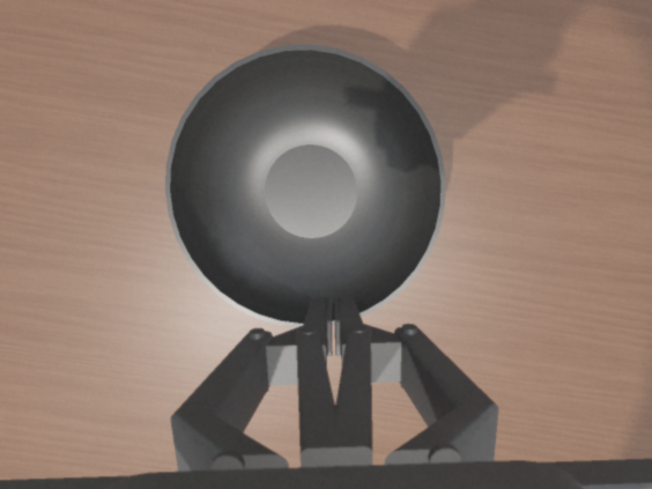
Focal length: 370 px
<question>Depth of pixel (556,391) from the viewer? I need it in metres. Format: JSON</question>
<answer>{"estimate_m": 0.318}</answer>
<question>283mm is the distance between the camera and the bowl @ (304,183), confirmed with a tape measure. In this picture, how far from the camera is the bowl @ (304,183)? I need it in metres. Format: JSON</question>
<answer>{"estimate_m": 0.283}</answer>
